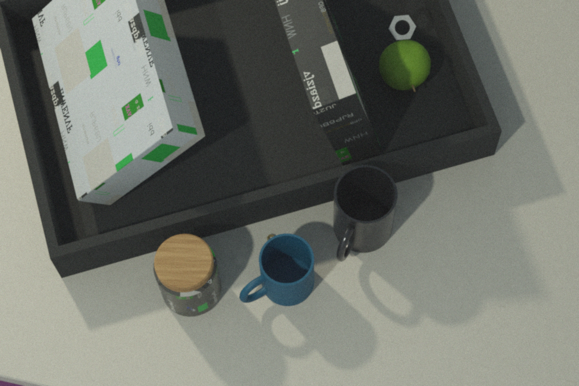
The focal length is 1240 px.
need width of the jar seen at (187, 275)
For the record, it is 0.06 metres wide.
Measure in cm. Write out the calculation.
Physical size ≈ 6.0 cm (as stated)
Answer: 6.0 cm
